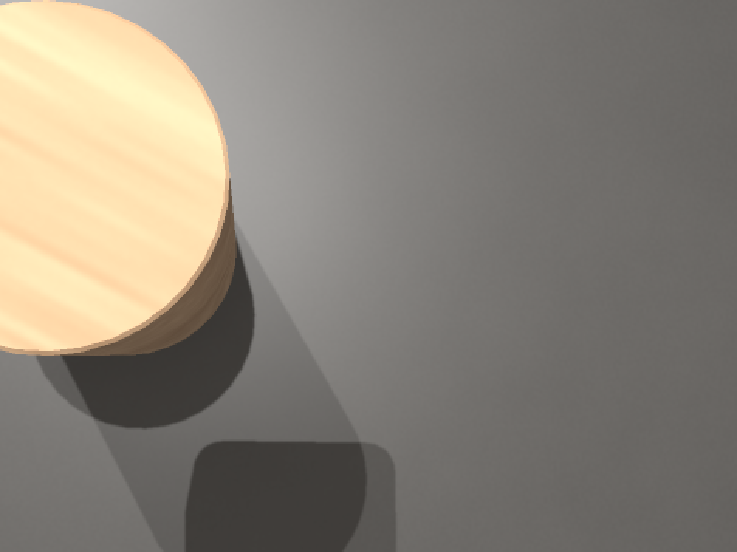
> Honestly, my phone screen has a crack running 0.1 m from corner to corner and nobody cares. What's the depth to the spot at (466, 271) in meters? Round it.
0.14 m.
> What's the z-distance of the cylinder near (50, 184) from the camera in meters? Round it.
0.07 m.
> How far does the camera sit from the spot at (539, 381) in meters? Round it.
0.14 m.
